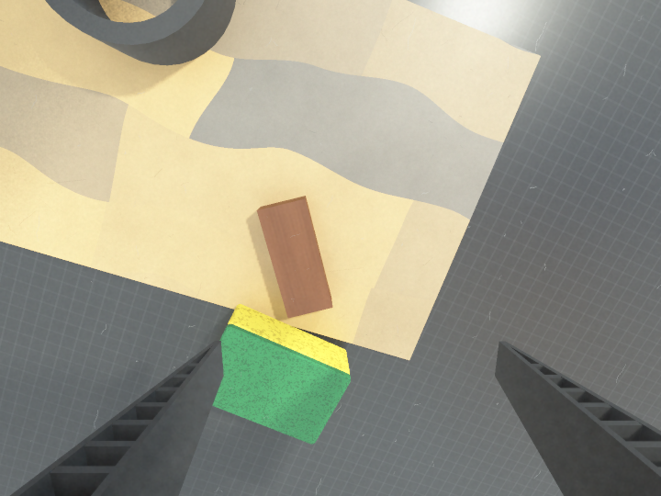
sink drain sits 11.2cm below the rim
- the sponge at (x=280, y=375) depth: 25.3cm
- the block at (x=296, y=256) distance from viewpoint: 25.6cm
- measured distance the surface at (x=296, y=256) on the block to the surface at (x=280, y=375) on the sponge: 8cm
